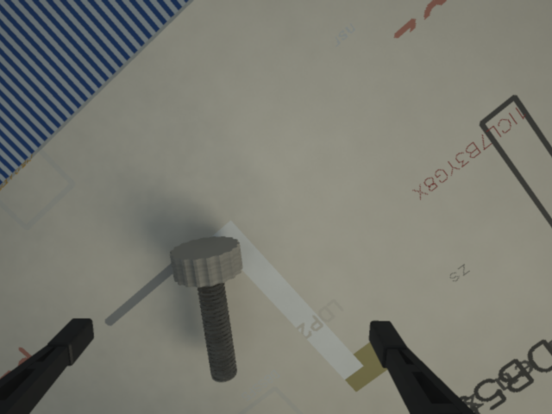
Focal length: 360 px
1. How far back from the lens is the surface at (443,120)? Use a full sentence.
The camera sees the surface at (443,120) at a depth of 6.1 in.
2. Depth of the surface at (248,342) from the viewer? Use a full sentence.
The distance from the camera to the surface at (248,342) is 6.8 in.
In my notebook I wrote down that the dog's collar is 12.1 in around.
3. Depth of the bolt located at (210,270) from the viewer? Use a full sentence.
The camera sees the bolt located at (210,270) at a depth of 5.3 in.
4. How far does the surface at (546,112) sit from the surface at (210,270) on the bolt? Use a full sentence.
Measured in 3D, the distance from the surface at (210,270) on the bolt to the surface at (546,112) is 6.1 in.
